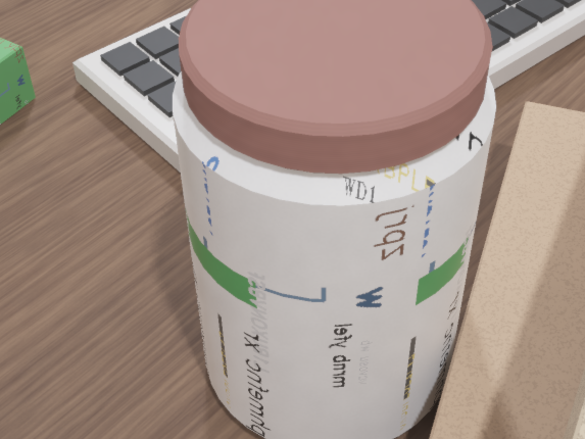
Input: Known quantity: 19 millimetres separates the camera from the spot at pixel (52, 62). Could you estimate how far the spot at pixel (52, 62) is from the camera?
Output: That 19 millimetres doesn't fit this picture. I'd estimate 454 millimetres.
